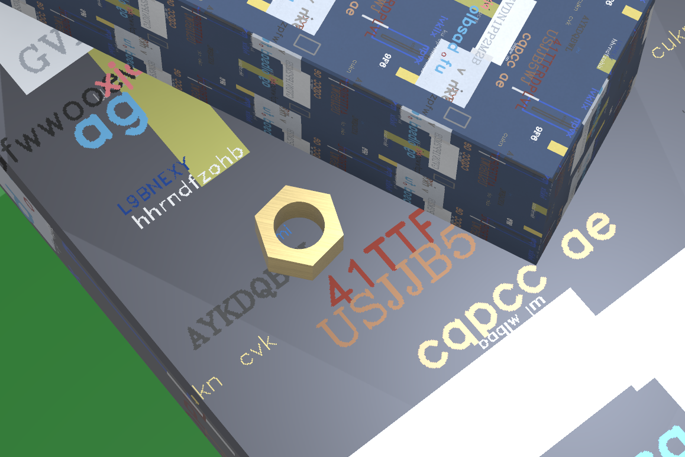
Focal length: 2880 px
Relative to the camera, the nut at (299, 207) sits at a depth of 37 inches.
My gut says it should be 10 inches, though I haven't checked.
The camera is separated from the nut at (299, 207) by 37 inches.
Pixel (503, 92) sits 35 inches from the camera.
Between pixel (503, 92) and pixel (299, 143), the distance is 4 inches.
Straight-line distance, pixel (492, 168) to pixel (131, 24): 5 inches.
